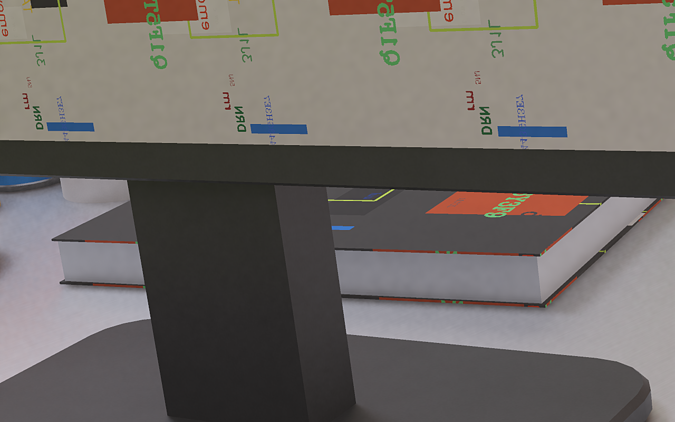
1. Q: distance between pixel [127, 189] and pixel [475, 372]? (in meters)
0.361
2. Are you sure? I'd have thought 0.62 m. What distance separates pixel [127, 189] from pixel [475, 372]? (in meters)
0.361
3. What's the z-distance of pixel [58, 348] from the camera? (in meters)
0.612
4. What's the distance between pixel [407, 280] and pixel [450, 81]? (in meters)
0.219
